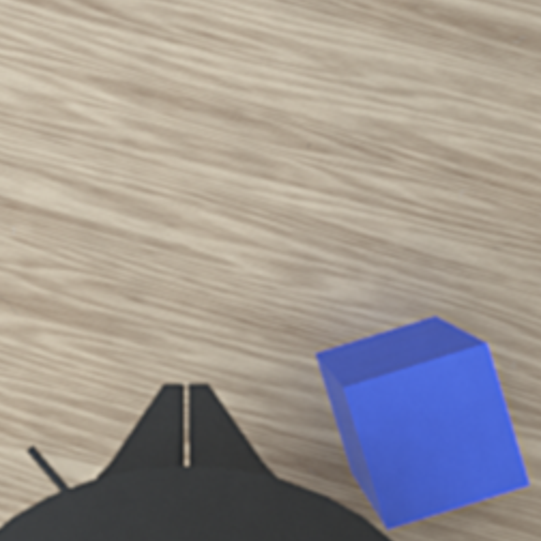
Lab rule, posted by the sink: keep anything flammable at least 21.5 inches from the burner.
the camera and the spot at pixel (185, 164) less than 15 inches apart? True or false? True
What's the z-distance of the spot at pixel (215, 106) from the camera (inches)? About 11.2 inches
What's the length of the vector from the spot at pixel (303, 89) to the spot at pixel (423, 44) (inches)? About 1.9 inches
